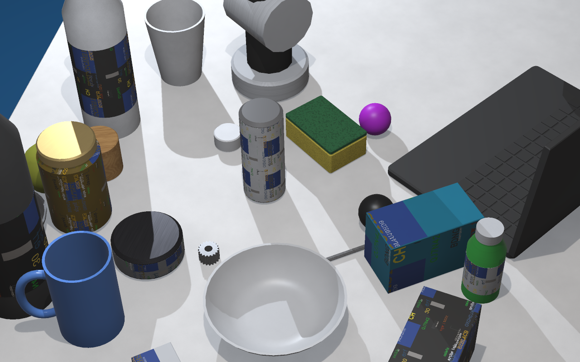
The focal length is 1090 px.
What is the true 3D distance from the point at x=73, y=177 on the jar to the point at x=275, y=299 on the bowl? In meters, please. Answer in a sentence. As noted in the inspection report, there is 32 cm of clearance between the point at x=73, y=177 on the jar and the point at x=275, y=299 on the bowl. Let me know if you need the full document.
The direct distance between the point at x=73, y=177 on the jar and the point at x=275, y=299 on the bowl works out to 0.32 meters.

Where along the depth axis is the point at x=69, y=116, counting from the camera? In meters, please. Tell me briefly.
The depth of the point at x=69, y=116 is 1.75 meters.

